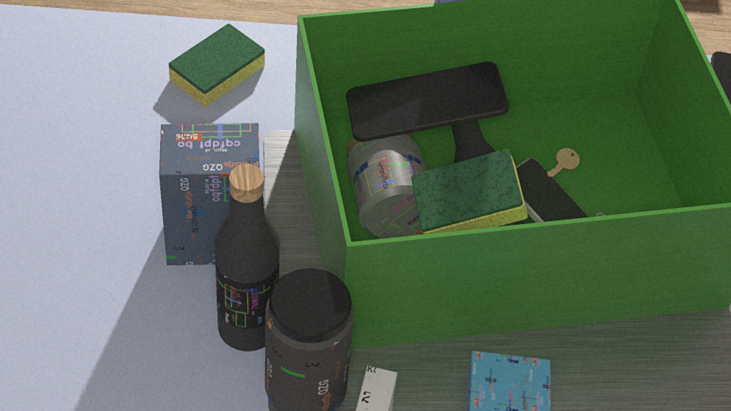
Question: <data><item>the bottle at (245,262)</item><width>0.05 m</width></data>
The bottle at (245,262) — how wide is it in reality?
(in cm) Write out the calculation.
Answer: Real size ~ 5.0 cm (as stated)
There's nothing to calculate: the width is 5.0 cm.
